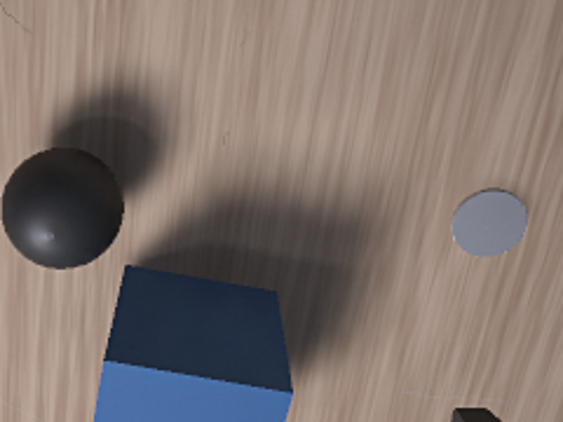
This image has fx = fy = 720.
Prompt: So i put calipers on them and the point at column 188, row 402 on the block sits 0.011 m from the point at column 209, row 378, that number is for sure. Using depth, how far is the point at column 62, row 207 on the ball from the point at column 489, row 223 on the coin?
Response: About 0.153 m.

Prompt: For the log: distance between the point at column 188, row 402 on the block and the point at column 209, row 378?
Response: 0.011 m.

